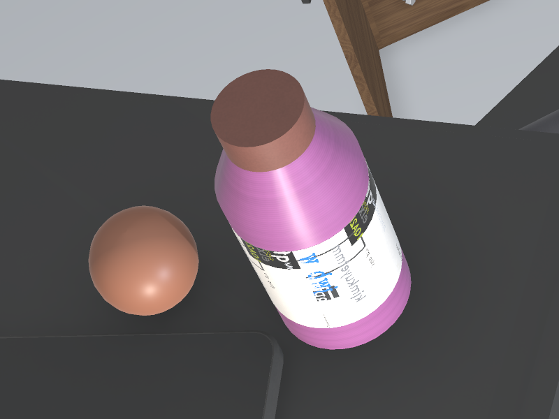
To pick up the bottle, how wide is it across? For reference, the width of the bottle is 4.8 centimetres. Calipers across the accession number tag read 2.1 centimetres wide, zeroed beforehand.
4.8 centimetres
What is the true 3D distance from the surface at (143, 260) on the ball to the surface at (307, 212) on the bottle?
8.7 centimetres
